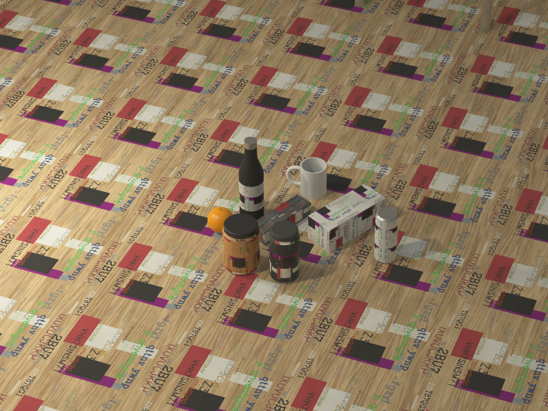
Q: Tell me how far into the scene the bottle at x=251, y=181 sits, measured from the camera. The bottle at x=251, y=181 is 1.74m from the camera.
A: 1.74m
